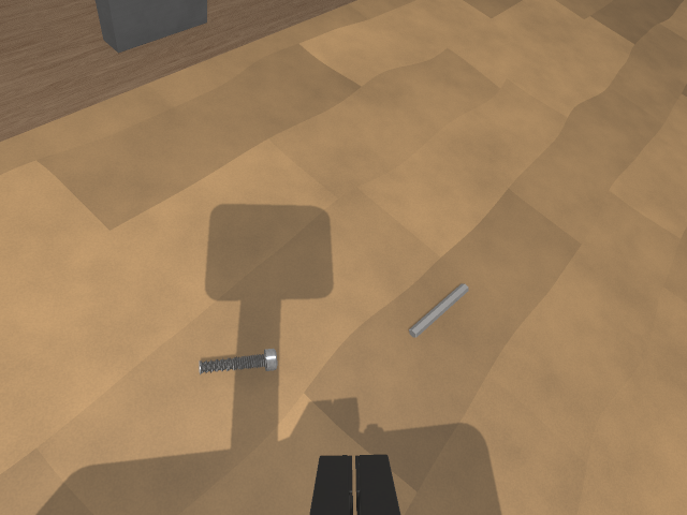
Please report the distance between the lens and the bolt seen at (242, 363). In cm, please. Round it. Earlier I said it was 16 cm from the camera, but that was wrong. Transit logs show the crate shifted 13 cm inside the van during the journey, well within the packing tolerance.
Approximately 19 cm.
